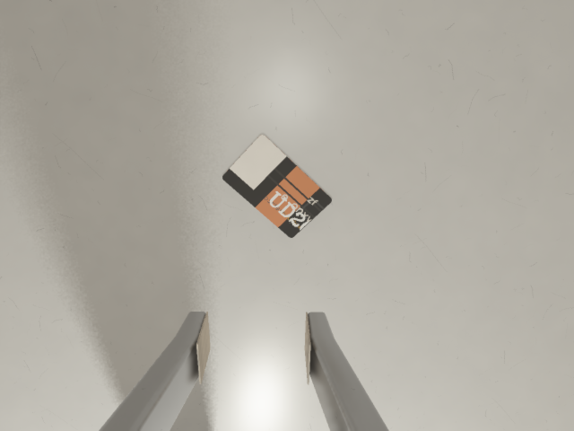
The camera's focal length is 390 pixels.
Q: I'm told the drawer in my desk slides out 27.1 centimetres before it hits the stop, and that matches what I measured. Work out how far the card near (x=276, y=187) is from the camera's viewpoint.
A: 34.1 centimetres
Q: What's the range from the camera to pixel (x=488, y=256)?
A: 36.5 centimetres
